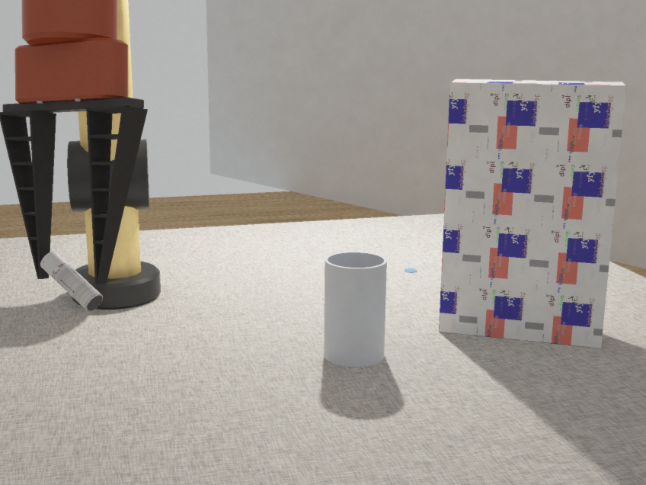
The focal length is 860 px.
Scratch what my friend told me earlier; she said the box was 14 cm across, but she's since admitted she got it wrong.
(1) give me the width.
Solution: I'd estimate 18 cm.
